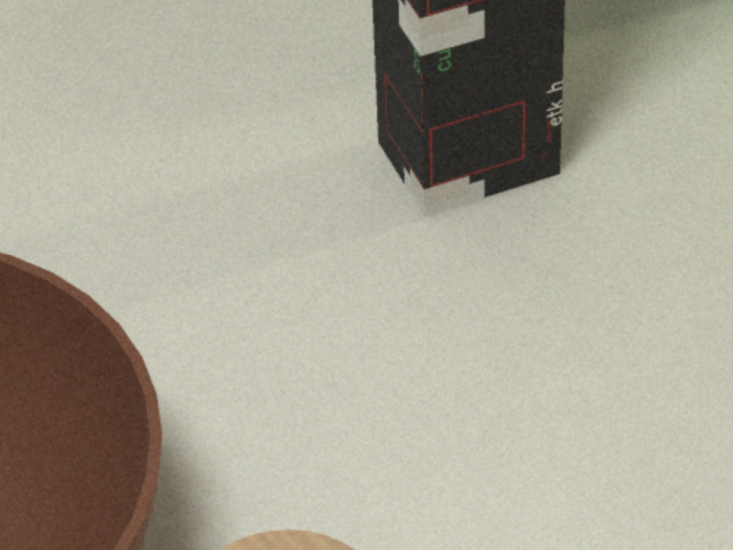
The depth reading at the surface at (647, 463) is 66.2 cm.
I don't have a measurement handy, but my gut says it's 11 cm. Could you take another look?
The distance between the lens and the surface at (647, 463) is 66.2 cm.
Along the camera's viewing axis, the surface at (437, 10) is 67.9 cm out.
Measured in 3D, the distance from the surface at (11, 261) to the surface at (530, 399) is 14.9 cm.
